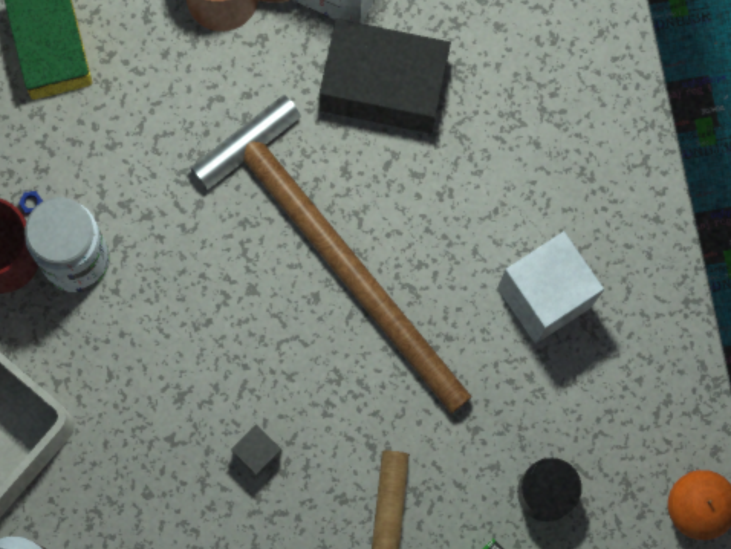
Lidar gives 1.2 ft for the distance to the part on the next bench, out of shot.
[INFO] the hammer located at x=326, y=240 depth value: 6 ft.
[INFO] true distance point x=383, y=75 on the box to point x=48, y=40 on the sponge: 1 ft.
